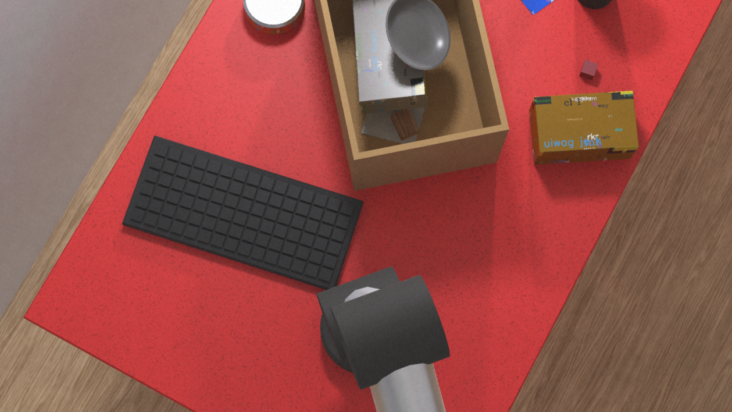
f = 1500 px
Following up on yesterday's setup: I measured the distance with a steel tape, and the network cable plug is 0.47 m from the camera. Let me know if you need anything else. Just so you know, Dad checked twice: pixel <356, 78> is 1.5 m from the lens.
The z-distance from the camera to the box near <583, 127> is 1.44 m.
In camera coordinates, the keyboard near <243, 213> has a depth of 1.46 m.
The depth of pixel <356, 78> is 1.5 m.
